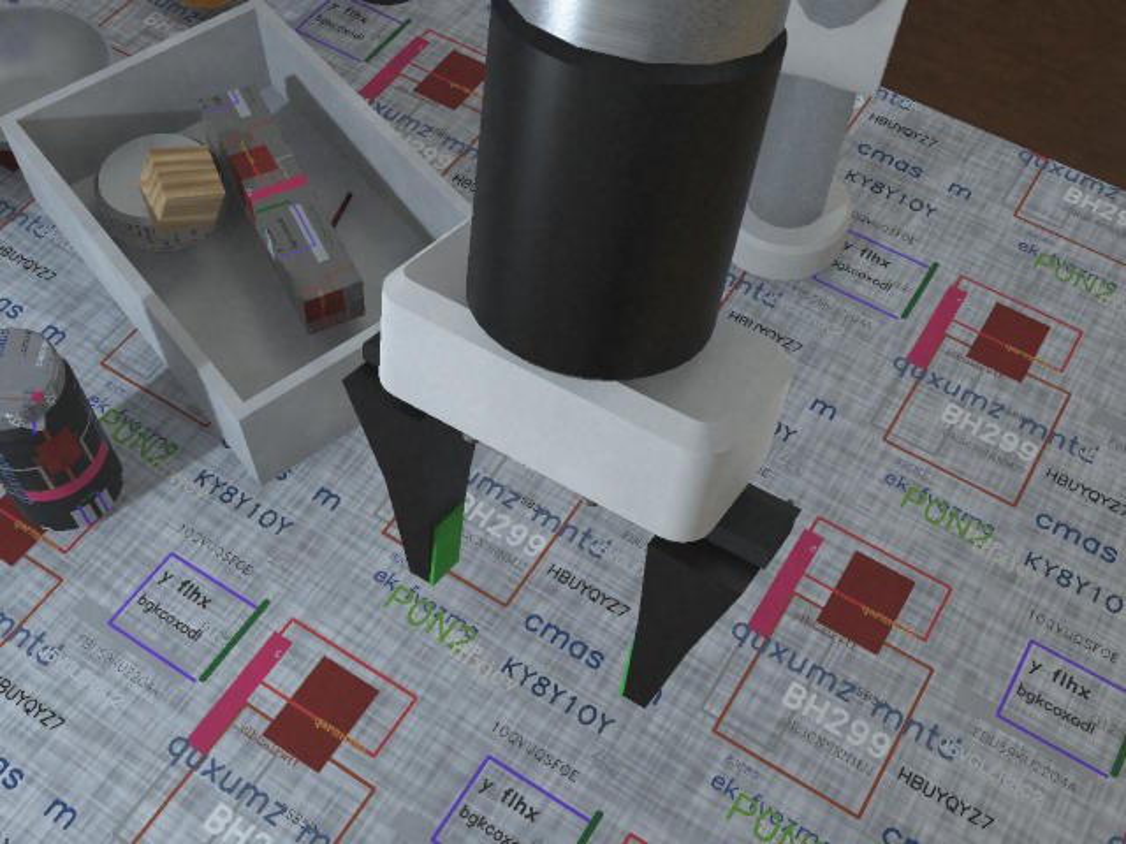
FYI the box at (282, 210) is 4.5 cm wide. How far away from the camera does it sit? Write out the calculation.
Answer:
Physical span = 4.5 cm (as stated)
Endpoints: (252, 223), (313, 191)
Span in pixels = sqrt((313 - 252)^2 + (223 - 191)^2) = 69 px
Focal length: about 1270 px
Distance = focal length * physical span / span in pixels = 1270 * 4.5 / 69 = 82.8 cm
